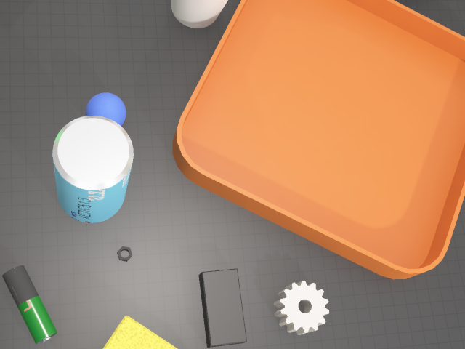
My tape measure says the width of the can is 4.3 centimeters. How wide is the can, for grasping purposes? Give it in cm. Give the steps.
True size = 4.3 cm (given)
There's nothing to calculate: the width is 4.3 cm.
